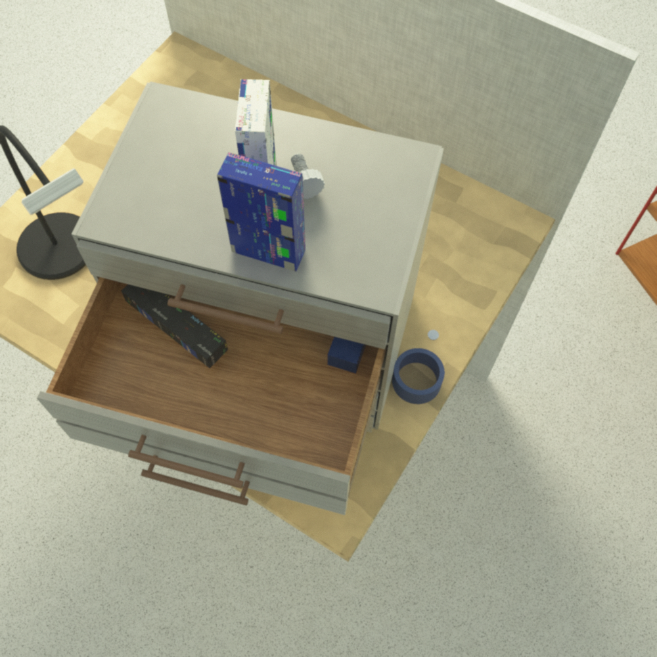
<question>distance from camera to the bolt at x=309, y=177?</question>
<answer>112 centimetres</answer>
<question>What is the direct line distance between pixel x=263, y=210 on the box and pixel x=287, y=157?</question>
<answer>23 centimetres</answer>
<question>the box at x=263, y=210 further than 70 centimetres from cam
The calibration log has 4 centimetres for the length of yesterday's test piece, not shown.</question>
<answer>yes</answer>
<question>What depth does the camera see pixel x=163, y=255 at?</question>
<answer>112 centimetres</answer>
